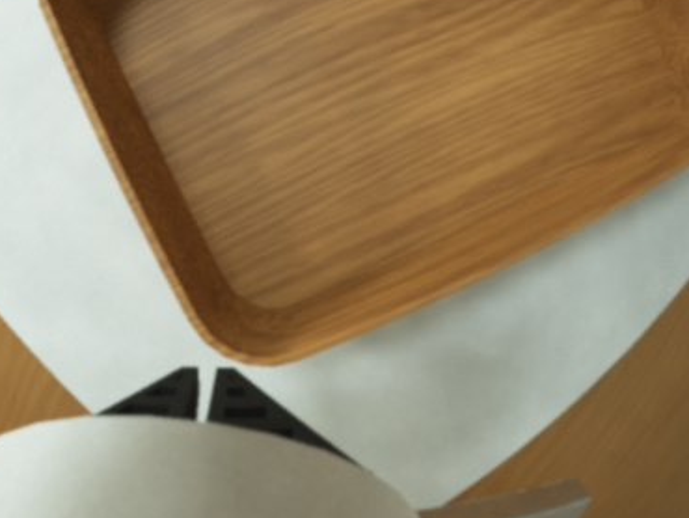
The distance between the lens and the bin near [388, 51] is 183 millimetres.
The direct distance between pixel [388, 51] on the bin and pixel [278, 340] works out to 130 millimetres.
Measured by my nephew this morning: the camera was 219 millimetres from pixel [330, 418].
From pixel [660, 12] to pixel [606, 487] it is 291 millimetres.
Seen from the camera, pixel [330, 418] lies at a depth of 219 millimetres.
